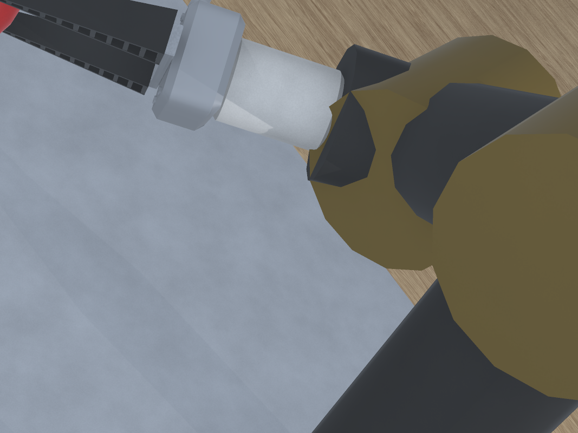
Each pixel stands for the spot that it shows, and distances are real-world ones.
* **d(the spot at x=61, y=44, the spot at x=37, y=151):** 0.29 metres.
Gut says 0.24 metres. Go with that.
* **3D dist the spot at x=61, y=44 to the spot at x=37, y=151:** 0.29 metres.
